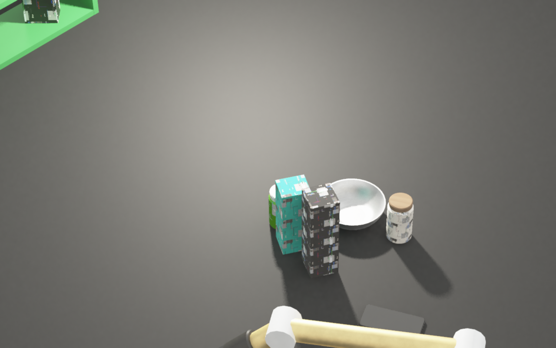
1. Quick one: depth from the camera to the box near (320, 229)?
3.41 m
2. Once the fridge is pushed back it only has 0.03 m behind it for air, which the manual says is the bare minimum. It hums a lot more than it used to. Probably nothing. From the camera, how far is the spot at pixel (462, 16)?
4.25 m
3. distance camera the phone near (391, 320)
3.4 m
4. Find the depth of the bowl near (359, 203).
3.69 m
